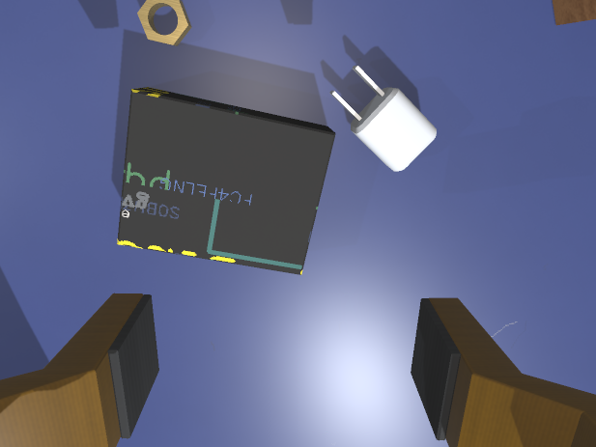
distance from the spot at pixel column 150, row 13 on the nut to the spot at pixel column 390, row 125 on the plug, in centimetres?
approximately 9.9cm
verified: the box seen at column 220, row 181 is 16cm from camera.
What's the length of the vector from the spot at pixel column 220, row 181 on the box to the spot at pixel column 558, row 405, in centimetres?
approximately 12.4cm
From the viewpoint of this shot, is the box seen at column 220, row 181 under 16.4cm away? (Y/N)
Y
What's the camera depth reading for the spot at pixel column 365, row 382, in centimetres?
approximately 22.4cm
